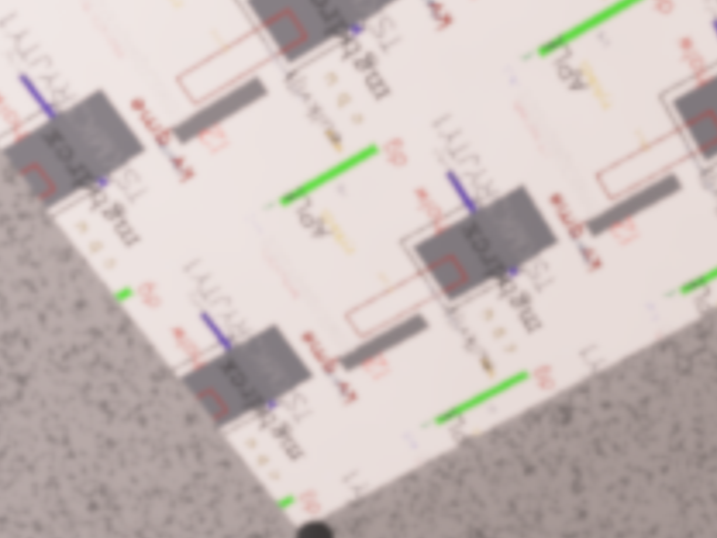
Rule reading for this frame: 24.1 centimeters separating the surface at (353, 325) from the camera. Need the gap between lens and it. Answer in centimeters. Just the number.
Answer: 24.1
